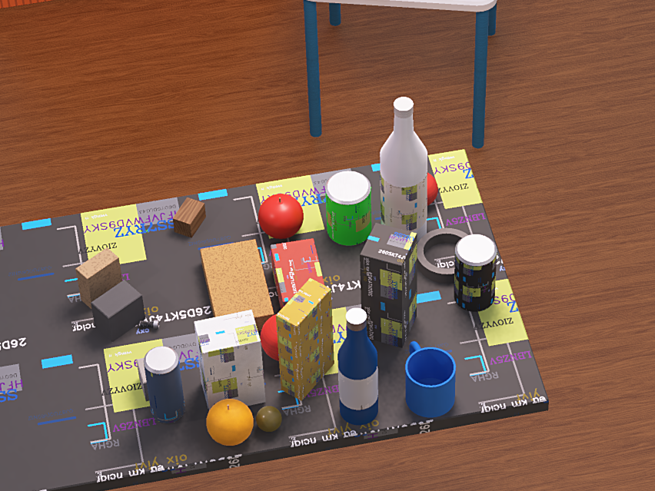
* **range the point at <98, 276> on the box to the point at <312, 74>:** 154cm
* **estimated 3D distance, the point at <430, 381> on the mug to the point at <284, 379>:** 23cm
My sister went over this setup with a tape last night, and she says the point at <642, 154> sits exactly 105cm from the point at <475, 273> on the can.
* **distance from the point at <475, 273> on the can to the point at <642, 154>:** 105cm
